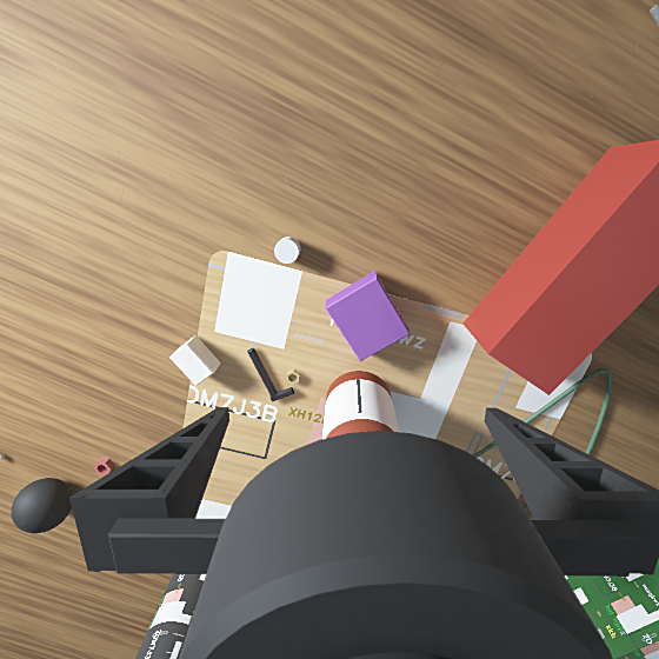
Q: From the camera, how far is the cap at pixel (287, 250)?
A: 26.5 centimetres
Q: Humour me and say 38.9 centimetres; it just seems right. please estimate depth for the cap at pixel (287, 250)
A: 26.5 centimetres
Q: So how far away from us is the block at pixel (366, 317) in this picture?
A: 27 centimetres
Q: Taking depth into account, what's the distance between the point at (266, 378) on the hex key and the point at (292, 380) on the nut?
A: 2 centimetres
